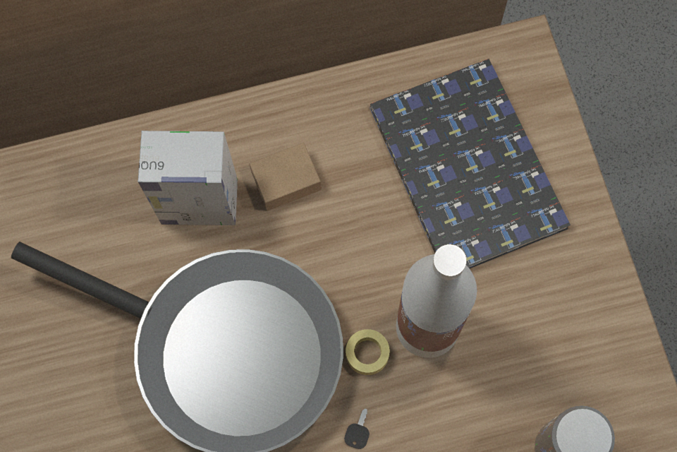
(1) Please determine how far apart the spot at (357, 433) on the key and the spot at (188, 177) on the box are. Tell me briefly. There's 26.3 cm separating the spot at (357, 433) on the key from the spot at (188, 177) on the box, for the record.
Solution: Using the given value, 26.3 cm.
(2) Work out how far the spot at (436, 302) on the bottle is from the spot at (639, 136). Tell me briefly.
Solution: Straight line: 106.3 cm.
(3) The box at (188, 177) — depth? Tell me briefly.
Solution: 89.8 cm from the camera.
